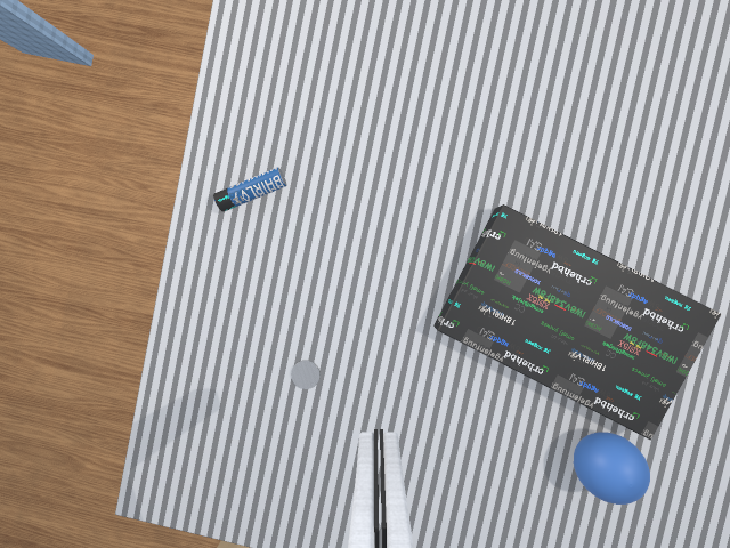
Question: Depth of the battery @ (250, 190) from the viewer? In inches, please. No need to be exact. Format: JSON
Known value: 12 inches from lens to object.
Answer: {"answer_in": 12}

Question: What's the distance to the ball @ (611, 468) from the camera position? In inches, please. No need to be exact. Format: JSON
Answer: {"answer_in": 11}

